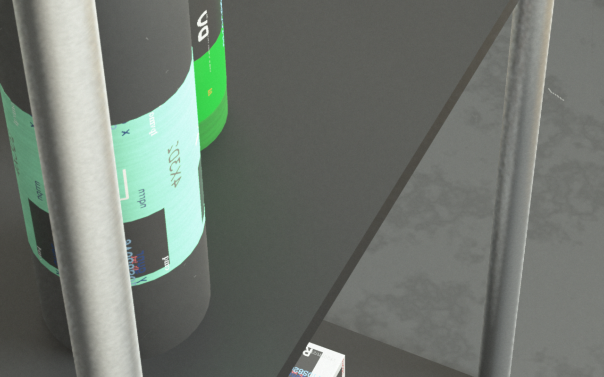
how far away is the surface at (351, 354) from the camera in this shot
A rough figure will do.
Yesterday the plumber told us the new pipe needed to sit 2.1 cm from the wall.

101 cm.

